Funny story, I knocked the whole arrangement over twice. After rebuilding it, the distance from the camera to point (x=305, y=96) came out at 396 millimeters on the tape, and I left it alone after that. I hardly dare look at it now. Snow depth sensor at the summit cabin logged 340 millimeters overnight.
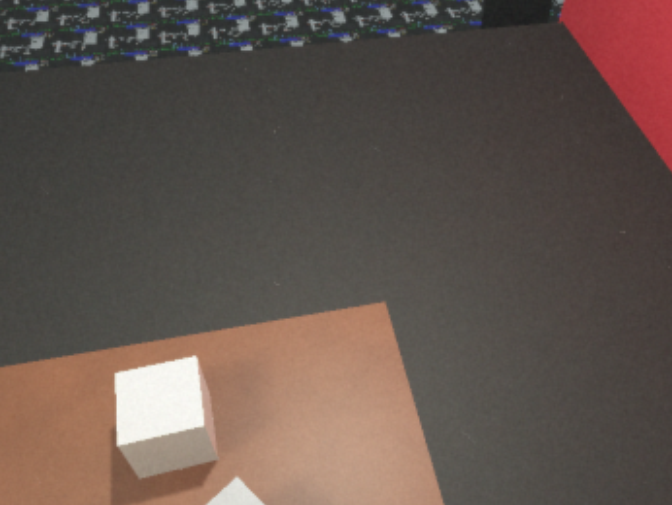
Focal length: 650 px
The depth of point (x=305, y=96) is 396 millimeters.
